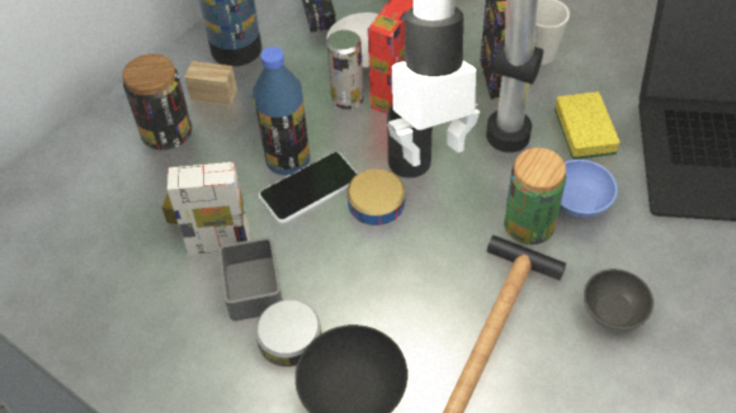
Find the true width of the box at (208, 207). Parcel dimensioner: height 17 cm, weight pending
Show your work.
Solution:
Distance from the camera ≈ 121.1 cm
Edges: (175, 214), (241, 199)
Apparent size = √((241 − 175)² + (214 − 199)²) = 68 px
Focal length ≈ 910 px
Physical size = distance from the camera × apparent size / focal length = 121.1 × 68 / 910 = 9.0 cm
